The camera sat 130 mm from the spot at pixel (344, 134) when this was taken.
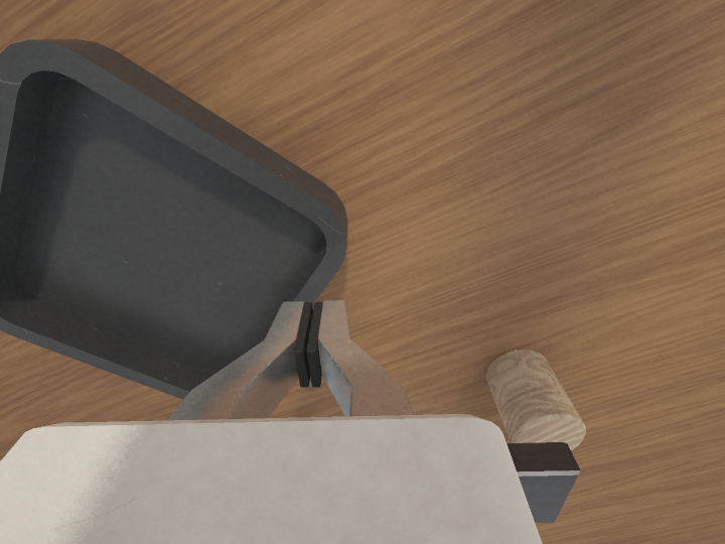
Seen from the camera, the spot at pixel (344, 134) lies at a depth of 130 mm.
